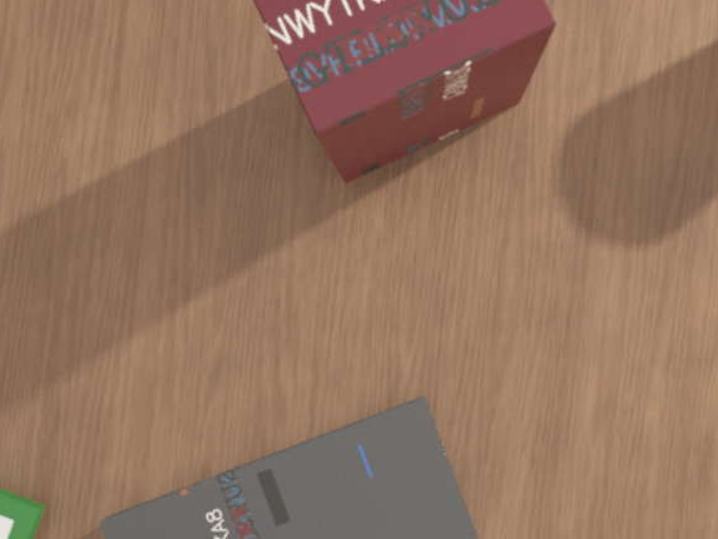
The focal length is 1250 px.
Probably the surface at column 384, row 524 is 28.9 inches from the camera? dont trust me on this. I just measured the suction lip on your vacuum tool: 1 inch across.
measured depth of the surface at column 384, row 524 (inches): 24.3
